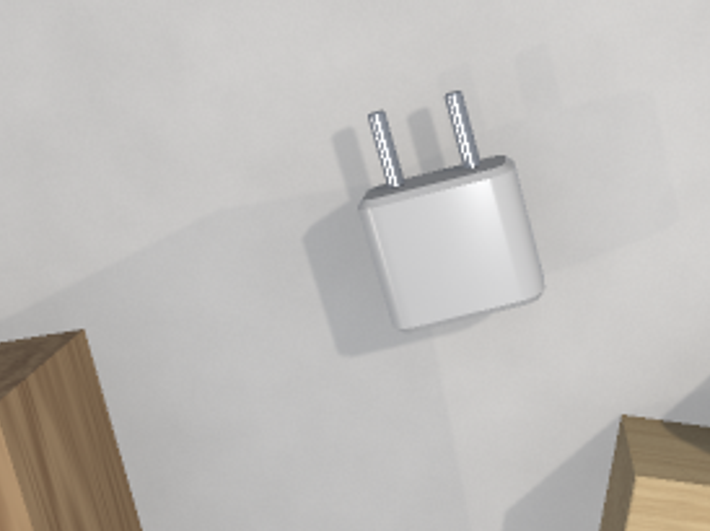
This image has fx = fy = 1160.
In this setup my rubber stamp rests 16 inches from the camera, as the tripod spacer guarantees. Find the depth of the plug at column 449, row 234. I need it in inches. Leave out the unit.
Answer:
10.7
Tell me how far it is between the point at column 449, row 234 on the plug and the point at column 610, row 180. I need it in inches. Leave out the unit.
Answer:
1.8
